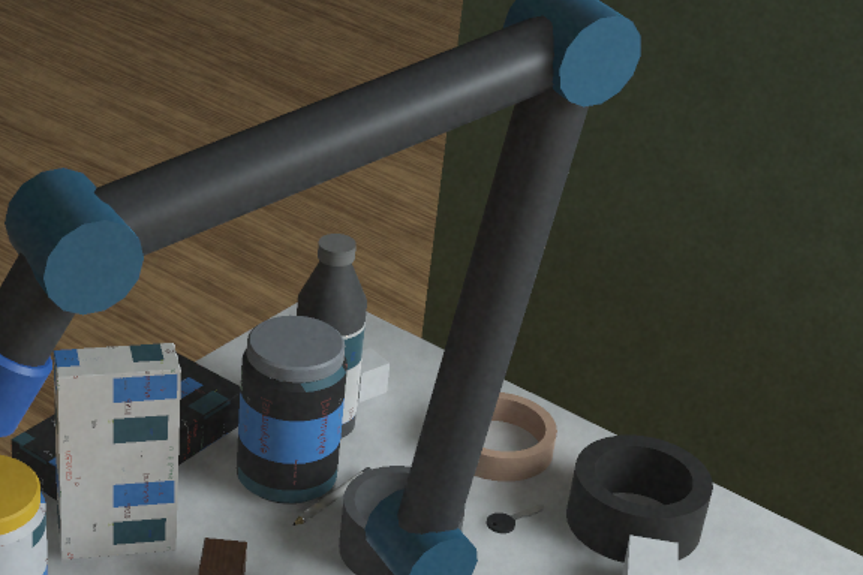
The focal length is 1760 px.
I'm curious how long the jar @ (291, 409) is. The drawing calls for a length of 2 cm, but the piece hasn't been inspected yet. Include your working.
Depth ≈ 139.4 cm
Endpoints: (287, 502), (296, 316)
Span in the image = √((296 − 287)² + (502 − 316)²) = 186 px
Real span = depth × span in the image ÷ focal length = 139.4 × 186 ÷ 1760 = 14.7 cm
